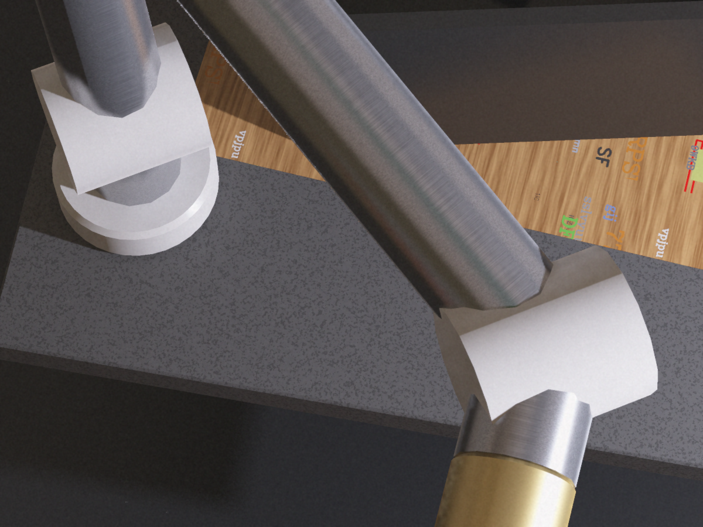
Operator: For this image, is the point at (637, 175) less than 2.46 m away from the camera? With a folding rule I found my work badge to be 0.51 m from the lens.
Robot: yes
